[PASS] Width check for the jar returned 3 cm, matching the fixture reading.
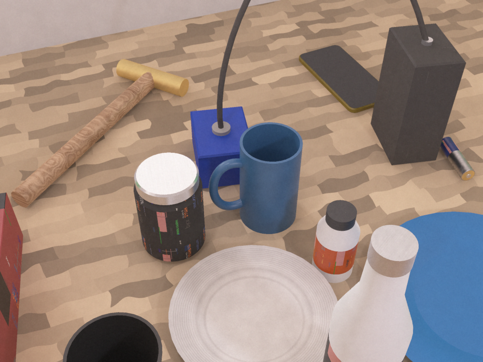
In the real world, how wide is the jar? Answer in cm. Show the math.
Actual size ≈ 3.0 cm, as given
No estimate is needed, so the answer is 3.0 cm.
